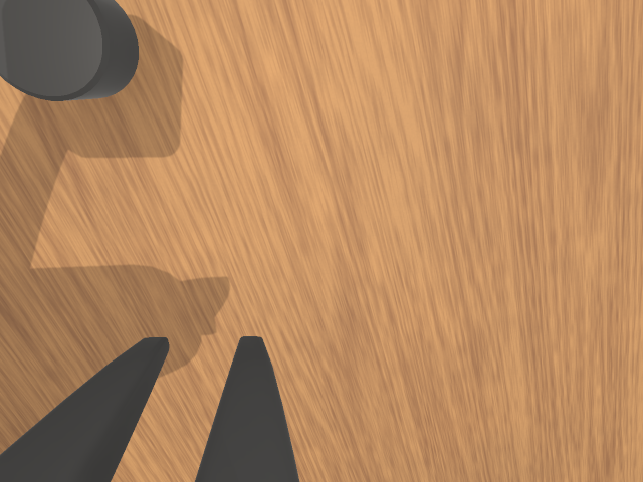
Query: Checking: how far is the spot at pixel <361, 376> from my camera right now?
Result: 17.3 cm
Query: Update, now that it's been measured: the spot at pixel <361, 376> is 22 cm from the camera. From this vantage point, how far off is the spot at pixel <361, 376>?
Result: 22 cm
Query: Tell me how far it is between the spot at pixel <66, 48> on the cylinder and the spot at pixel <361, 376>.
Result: 19.6 cm
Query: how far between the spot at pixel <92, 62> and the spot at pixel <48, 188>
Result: 6.9 cm
